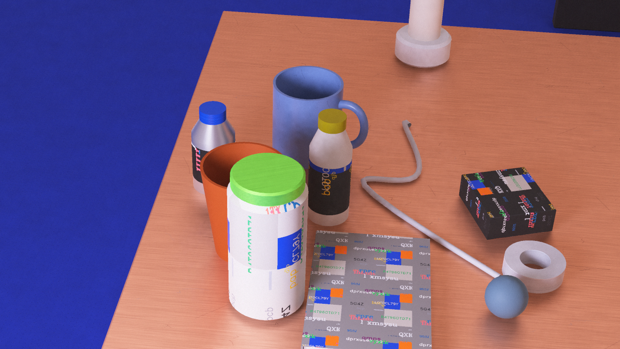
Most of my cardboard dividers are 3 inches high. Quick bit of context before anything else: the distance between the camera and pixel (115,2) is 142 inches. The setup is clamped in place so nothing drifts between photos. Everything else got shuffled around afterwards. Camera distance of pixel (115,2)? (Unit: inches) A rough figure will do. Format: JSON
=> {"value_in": 142}
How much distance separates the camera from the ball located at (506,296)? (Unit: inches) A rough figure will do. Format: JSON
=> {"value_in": 45}
